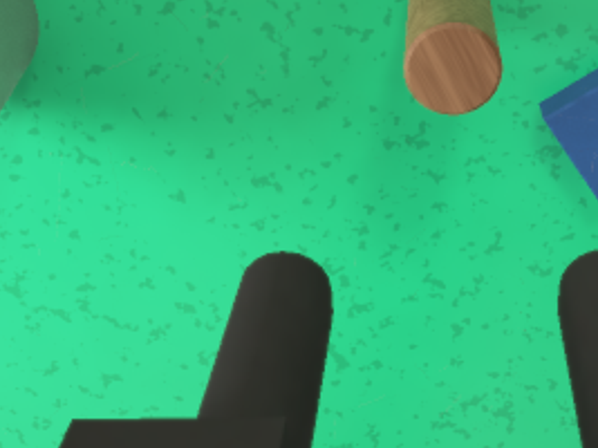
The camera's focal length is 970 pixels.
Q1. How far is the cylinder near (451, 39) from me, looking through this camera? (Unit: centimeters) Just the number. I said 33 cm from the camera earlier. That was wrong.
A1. 24.8

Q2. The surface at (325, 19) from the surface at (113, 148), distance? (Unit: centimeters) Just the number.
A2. 9.2

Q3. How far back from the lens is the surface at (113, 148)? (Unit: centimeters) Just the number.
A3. 36.1

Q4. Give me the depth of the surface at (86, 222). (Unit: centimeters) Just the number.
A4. 37.8

